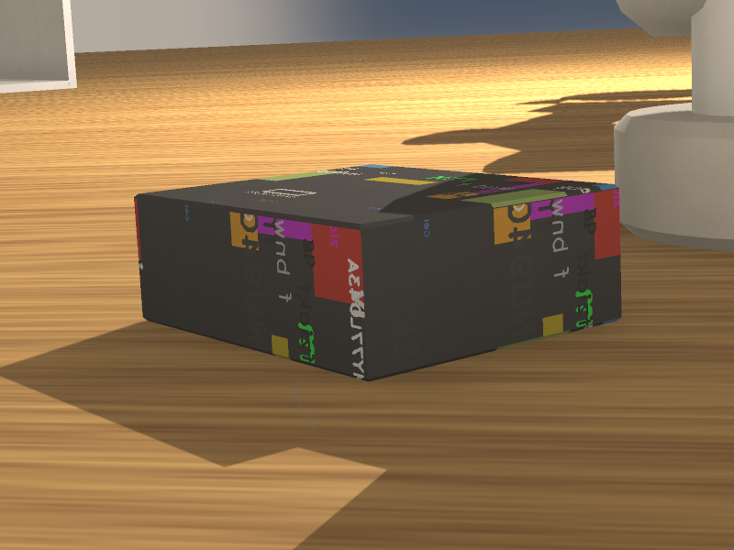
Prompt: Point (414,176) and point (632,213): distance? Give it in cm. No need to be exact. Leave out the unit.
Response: 10

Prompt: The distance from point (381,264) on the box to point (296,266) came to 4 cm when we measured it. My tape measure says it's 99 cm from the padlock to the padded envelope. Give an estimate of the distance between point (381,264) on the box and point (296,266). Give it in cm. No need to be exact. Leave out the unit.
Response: 4

